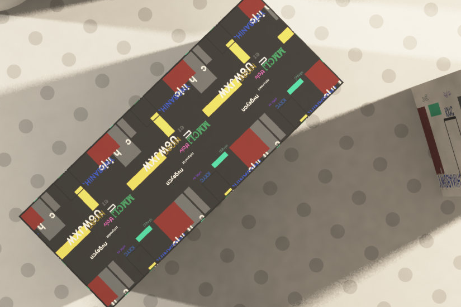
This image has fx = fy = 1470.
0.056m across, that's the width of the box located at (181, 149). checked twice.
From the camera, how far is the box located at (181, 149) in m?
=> Depth: 0.631 m.
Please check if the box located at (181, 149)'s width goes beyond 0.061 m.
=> no
